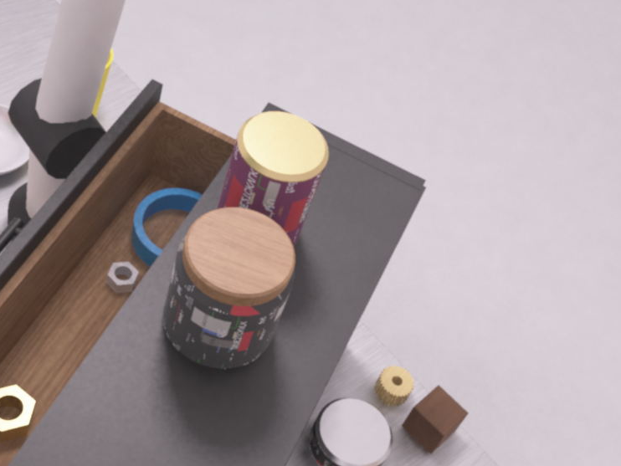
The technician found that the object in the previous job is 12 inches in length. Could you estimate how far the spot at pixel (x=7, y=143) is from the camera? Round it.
Somewhere near 51 inches.
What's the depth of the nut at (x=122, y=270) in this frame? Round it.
About 40 inches.
